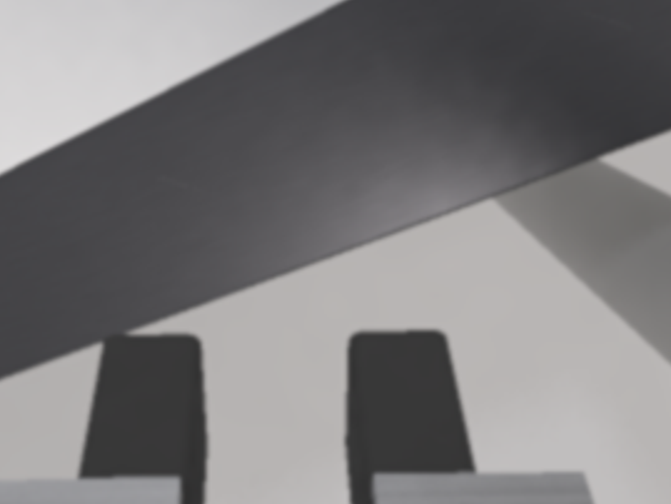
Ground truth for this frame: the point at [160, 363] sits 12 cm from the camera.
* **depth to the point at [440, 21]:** 41.9 cm.
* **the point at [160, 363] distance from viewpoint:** 12 cm.
